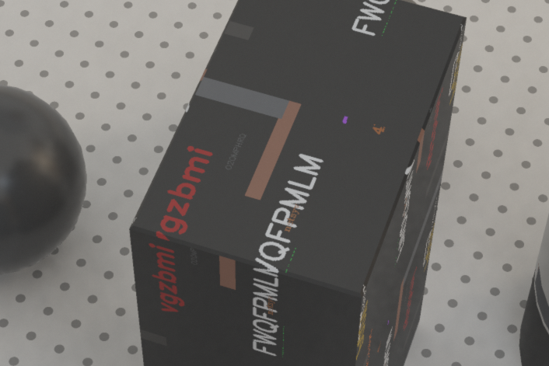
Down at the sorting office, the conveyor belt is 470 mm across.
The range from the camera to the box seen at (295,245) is 433 mm.
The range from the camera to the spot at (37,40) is 685 mm.
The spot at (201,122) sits 455 mm from the camera.
